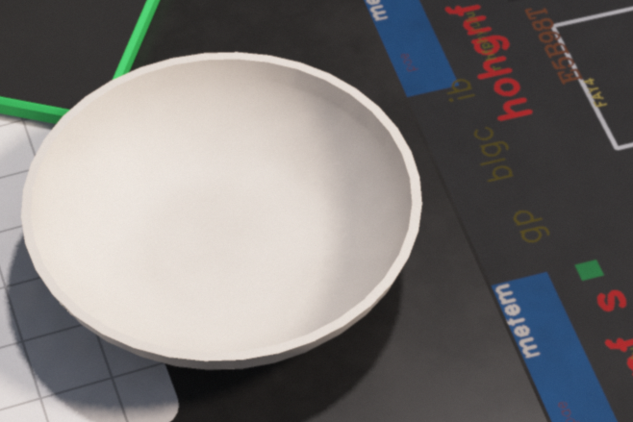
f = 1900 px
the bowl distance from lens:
25 inches.
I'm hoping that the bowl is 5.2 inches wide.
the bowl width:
4.9 inches.
